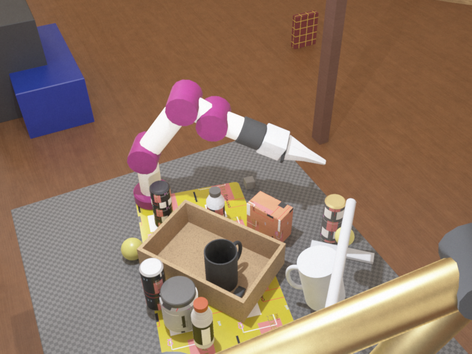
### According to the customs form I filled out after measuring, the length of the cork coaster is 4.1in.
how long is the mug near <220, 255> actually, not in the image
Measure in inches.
I'd put the mug near <220, 255> at 4.3in.

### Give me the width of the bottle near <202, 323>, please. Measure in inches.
Just about 1.7in.

